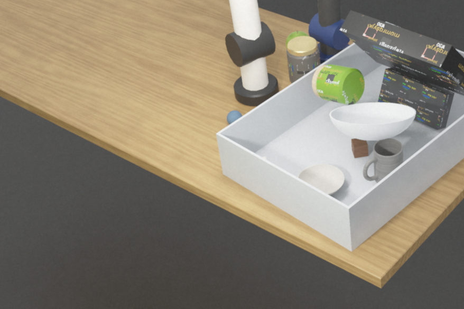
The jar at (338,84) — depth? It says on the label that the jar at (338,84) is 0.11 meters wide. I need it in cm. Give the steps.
Real size = 11.0 cm (given)
Endpoints: (334, 102), (342, 66)
Apparent size = √((342 − 334)² + (102 − 66)²) = 37 px
Focal length ≈ 940 px
Depth = focal length × real size ÷ apparent size = 940 × 11.0 ÷ 37 = 279.5 cm
